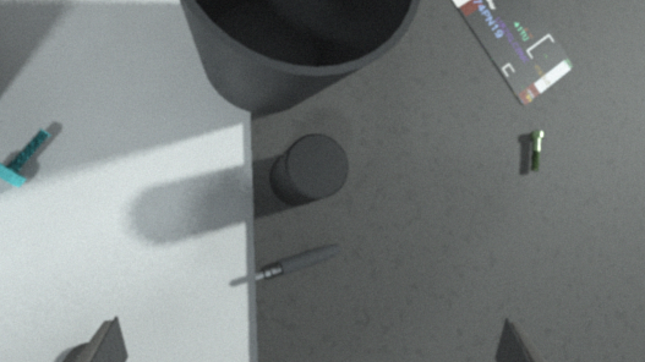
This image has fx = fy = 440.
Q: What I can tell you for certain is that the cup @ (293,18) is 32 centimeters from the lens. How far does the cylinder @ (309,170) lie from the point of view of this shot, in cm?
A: Seen from the camera, the cylinder @ (309,170) lies at a depth of 25.4 centimeters.
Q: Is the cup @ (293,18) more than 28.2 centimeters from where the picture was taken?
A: Yes.
